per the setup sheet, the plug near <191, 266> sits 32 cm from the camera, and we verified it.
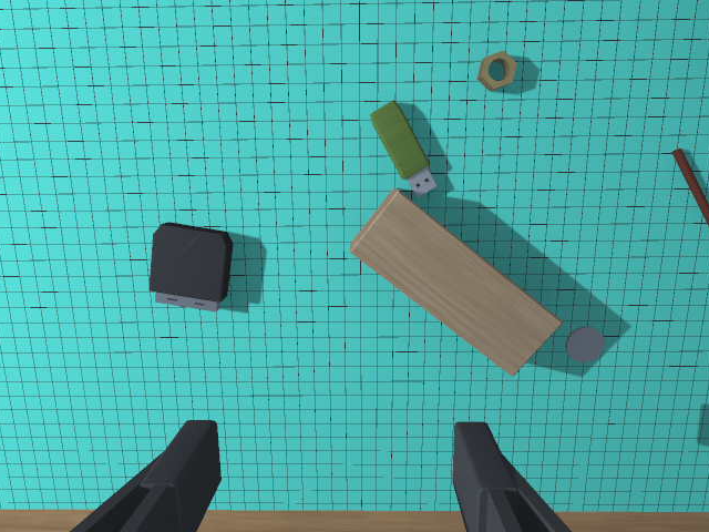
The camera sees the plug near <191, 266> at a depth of 32 cm.
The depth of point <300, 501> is 37.9 cm.
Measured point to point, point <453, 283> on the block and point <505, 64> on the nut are 14.6 cm apart.
